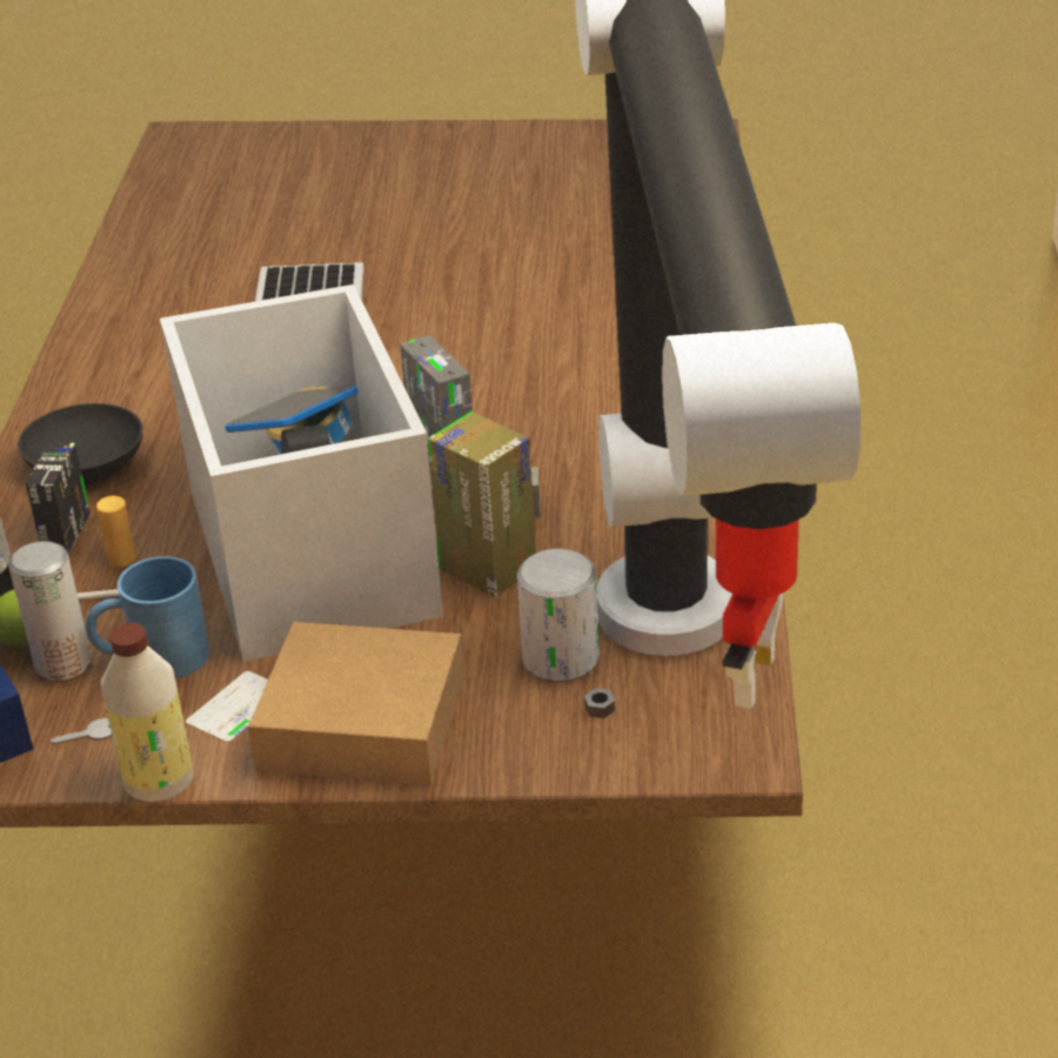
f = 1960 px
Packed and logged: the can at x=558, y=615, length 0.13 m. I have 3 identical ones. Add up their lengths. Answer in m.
0.39 m.
